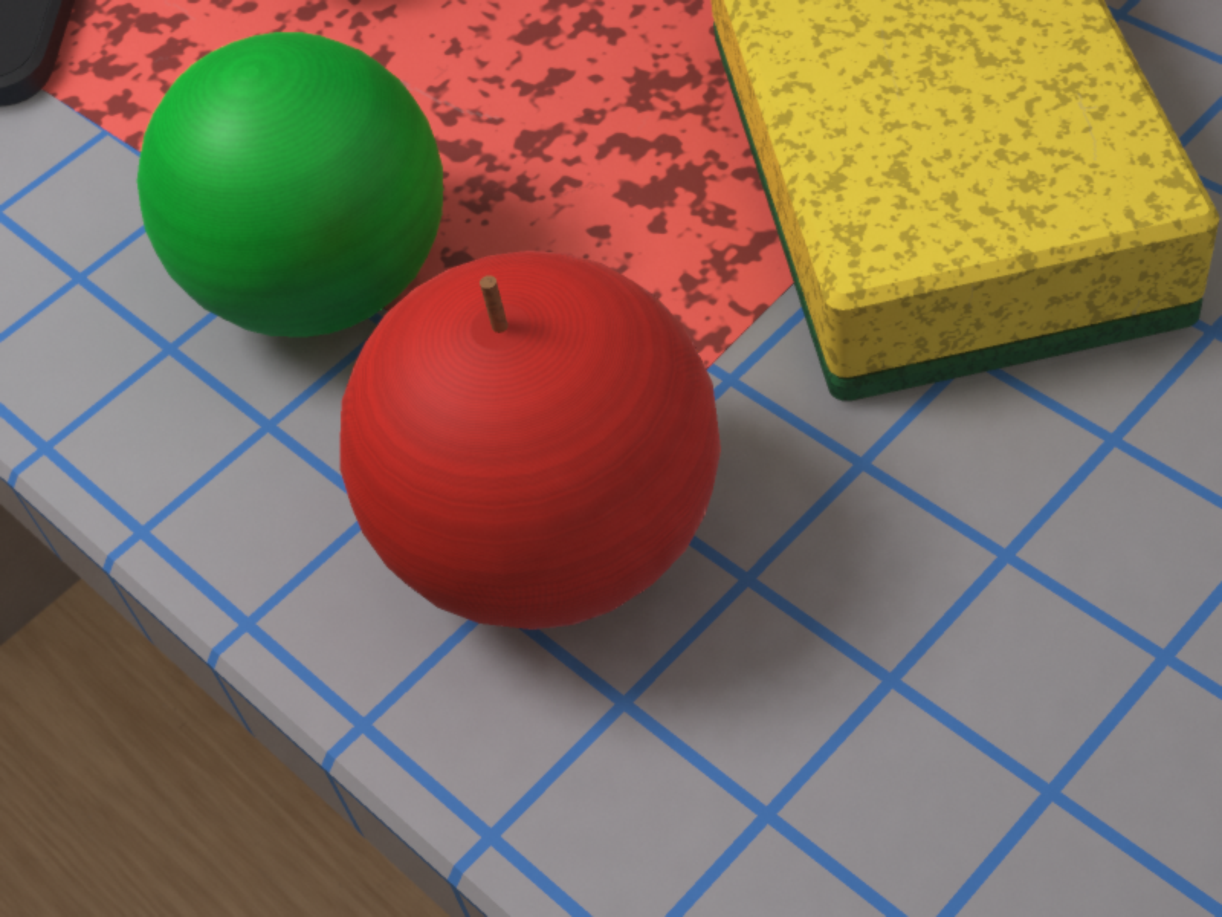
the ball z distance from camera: 31.5 cm
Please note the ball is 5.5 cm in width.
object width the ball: 5.5 cm
